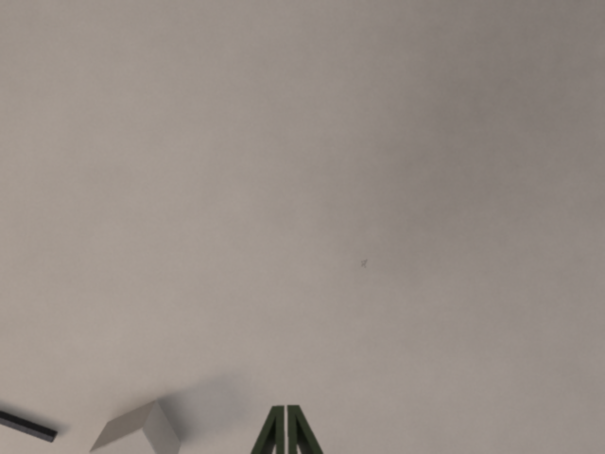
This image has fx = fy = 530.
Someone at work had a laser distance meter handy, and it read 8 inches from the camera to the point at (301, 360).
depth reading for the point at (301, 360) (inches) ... 8
